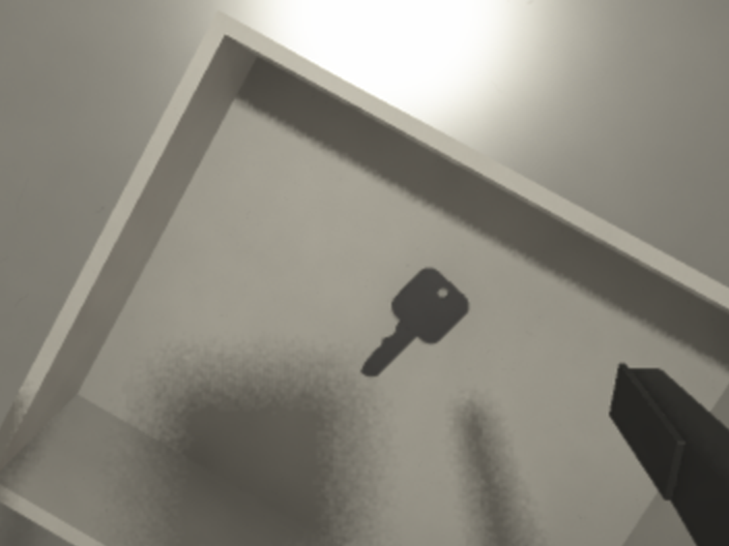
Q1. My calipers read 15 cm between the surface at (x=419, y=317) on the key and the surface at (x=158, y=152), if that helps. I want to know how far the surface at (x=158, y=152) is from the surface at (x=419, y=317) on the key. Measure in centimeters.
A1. 15

